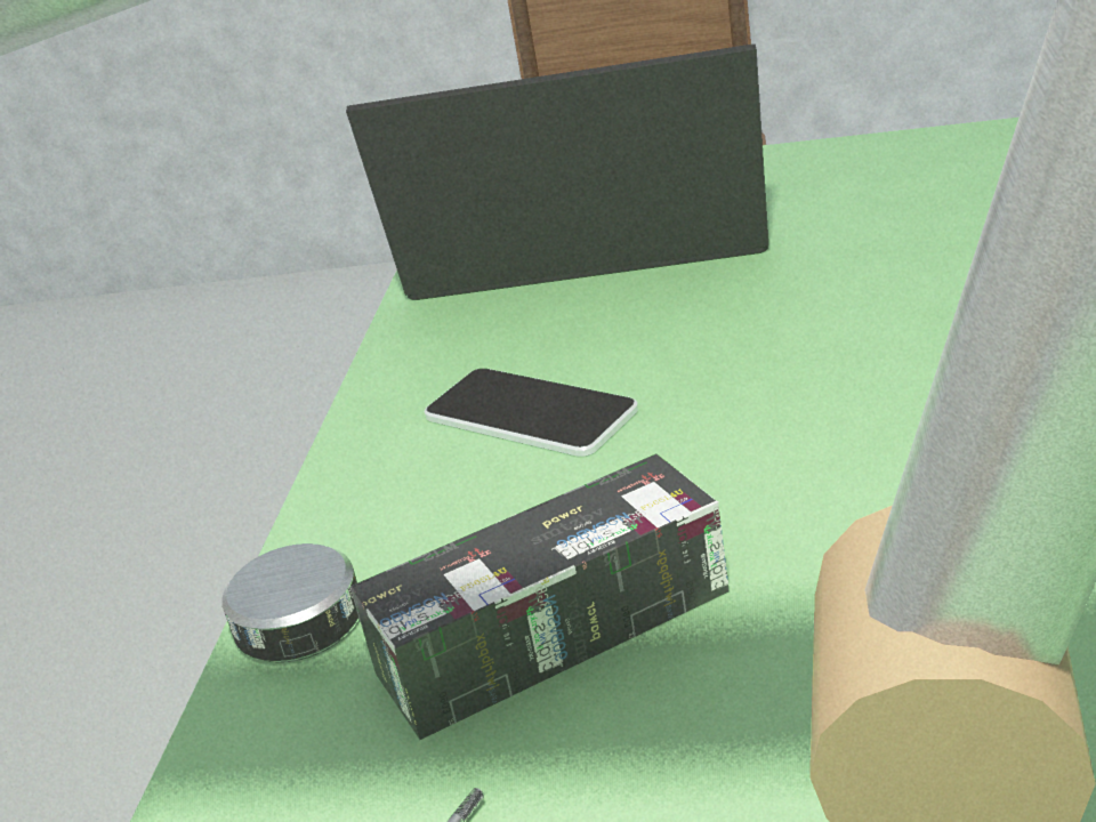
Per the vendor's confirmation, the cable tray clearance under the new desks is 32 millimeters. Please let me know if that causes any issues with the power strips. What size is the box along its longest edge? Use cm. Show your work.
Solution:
Distance from the camera ≈ 82.8 cm
Endpoints: (374, 667), (719, 517)
Size in pixels = √((719 − 374)² + (667 − 517)²) = 376 px
Focal length ≈ 1400 px
True size = distance from the camera × size in pixels ÷ focal length = 82.8 × 376 ÷ 1400 = 22.2 cm
